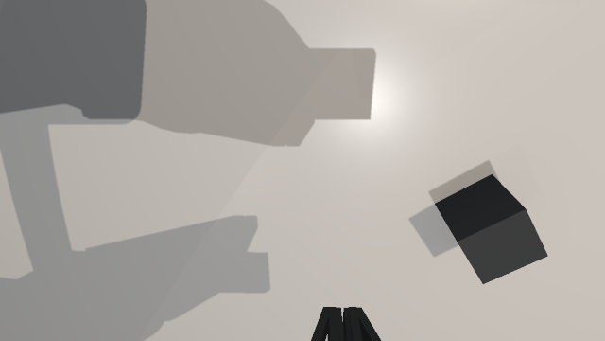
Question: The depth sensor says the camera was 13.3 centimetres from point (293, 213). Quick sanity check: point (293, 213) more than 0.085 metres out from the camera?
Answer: yes

